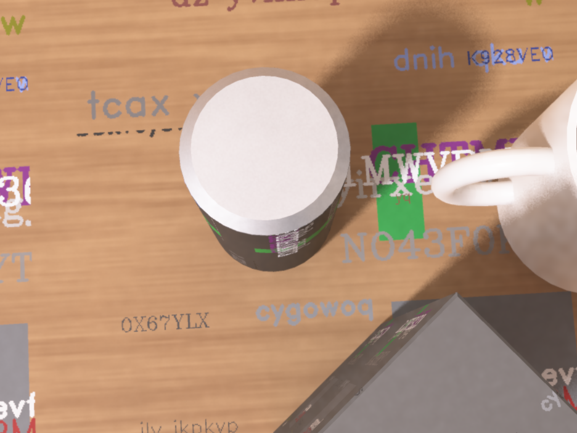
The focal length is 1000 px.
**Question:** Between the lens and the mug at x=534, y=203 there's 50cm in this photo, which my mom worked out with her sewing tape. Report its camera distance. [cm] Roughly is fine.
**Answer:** 50

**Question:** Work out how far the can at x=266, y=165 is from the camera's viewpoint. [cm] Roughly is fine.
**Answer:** 40

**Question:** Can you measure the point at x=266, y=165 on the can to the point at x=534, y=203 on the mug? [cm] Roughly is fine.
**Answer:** 16

